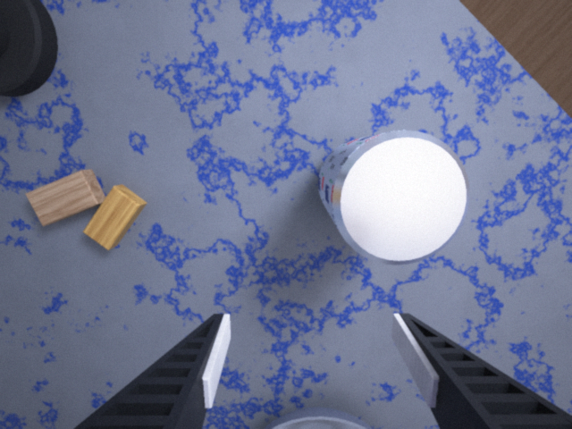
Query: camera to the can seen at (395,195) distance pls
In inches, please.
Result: about 6.6 inches
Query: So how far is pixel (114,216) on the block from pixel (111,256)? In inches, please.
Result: about 1.9 inches
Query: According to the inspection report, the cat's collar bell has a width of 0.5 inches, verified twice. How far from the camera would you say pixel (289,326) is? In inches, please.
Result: about 12 inches
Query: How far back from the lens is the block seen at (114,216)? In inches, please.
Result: about 10.7 inches
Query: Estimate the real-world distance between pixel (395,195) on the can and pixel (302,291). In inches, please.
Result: about 6.3 inches
